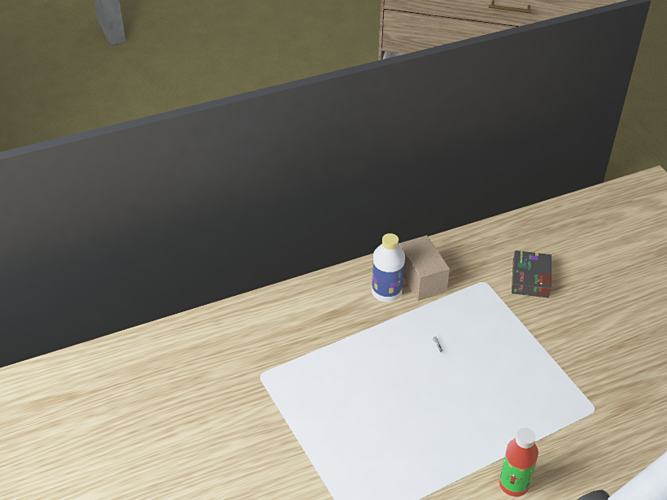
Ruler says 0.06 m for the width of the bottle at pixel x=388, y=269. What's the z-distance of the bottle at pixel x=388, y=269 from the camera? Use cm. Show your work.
Real size ≈ 6.0 cm (as stated)
Endpoints: (372, 266), (403, 268)
Size in the image = √((403 - 372)² + (268 - 266)²) = 31 px
Focal length ≈ 1030 px
Depth = focal length × real size / size in the image = 1030 × 6.0 / 31 = 199.4 cm
